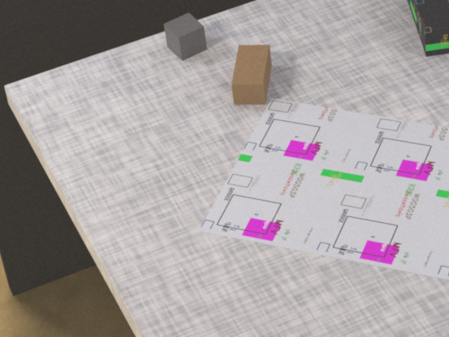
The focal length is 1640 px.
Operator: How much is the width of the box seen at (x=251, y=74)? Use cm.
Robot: Looks like 4 cm.
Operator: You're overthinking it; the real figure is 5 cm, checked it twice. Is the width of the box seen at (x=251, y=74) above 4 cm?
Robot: yes
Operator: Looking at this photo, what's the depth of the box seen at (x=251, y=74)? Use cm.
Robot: The depth is 224 cm.
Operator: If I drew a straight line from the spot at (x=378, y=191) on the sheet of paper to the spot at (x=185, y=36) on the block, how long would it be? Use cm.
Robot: It comes to 40 cm.
